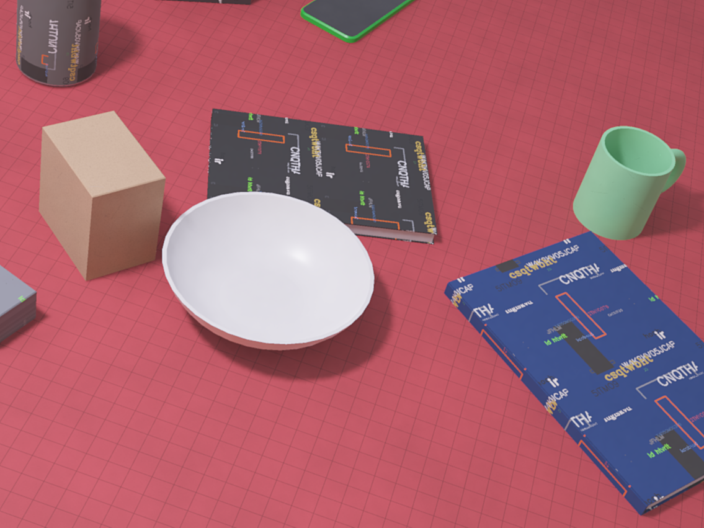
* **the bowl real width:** 16.7 cm
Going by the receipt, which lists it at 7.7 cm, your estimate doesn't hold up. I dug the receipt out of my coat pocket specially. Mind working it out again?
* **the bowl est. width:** 7.7 cm
